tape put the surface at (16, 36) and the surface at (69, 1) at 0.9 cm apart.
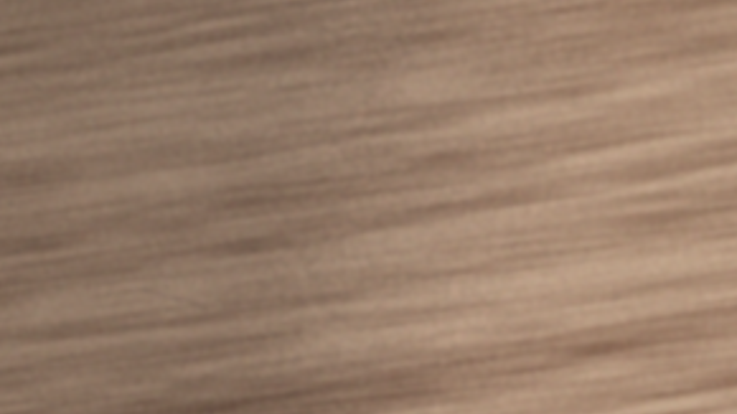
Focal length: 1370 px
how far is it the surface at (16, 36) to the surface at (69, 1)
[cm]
0.9
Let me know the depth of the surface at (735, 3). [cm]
19.2
